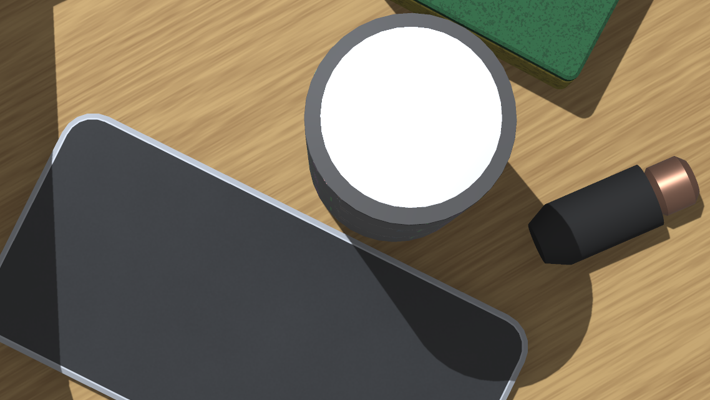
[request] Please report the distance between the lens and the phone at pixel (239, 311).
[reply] 64.3 centimetres.
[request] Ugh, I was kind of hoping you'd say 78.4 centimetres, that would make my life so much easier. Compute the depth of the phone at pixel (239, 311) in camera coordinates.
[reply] 64.3 centimetres.
